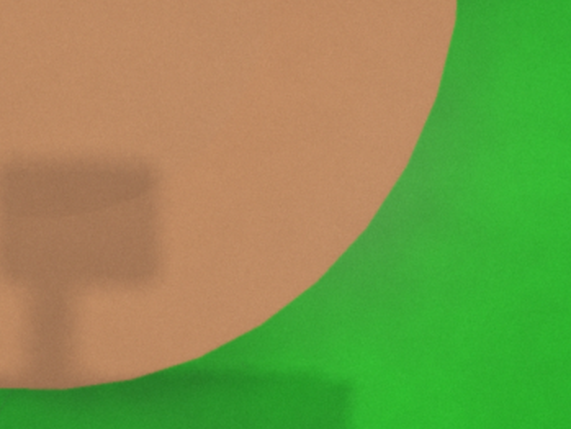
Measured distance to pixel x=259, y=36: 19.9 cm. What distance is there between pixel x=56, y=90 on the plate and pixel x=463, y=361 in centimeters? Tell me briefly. 19.7 cm
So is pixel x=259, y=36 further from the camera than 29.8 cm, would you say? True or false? false
